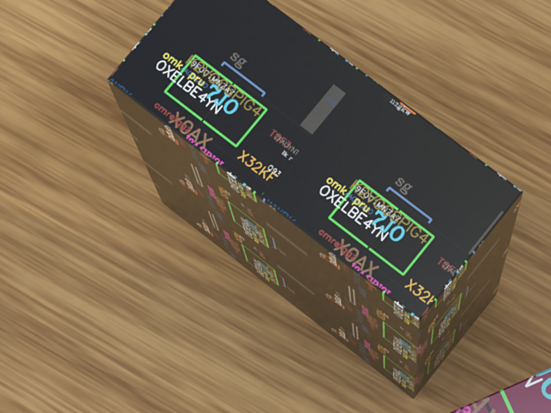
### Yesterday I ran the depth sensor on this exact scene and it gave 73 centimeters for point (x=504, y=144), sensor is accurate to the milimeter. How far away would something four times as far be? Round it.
Going by the figure you gave, it's 292 centimeters.

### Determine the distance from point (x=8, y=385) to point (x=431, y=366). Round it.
A straight line from point (x=8, y=385) to point (x=431, y=366) would be 15 centimeters long.

